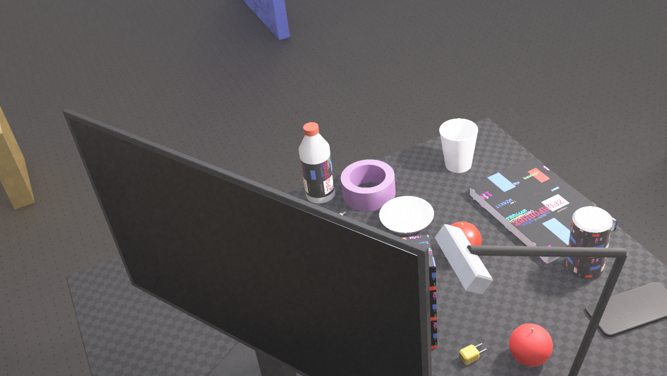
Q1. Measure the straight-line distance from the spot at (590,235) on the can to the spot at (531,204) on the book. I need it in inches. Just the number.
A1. 8.3

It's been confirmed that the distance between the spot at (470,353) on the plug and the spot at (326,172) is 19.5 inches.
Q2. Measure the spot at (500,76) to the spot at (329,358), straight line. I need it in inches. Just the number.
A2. 97.2

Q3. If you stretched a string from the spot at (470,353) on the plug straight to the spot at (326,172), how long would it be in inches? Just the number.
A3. 19.5

